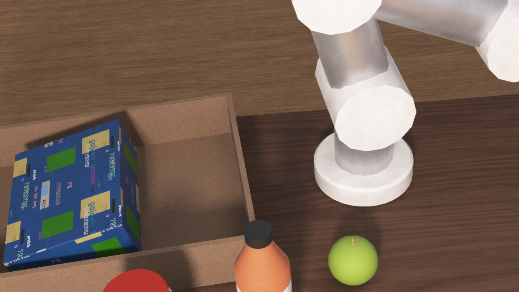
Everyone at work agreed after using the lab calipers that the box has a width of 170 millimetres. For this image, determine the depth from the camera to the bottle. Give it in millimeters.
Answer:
890 millimetres
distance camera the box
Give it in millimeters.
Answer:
1085 millimetres
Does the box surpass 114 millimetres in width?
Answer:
yes
